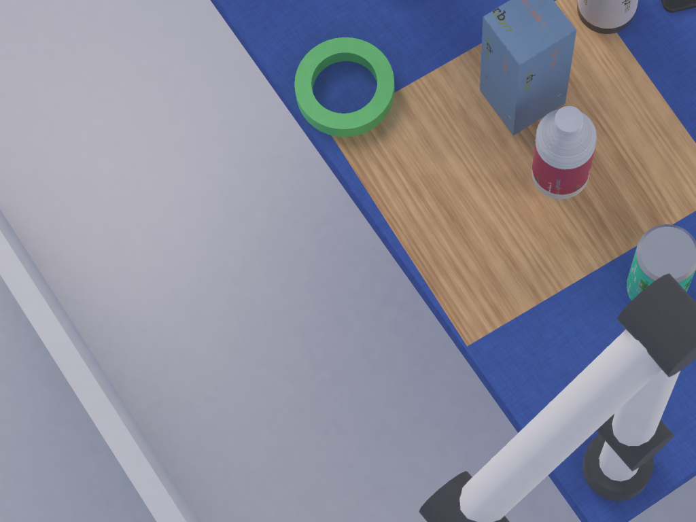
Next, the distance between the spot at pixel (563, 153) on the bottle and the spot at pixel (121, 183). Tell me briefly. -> Around 1.22 m, point to point.
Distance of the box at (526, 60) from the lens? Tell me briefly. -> 1.97 m from the camera.
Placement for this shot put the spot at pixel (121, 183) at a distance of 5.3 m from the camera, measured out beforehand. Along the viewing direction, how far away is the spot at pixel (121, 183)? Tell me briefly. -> The stated value is 5.3 m.
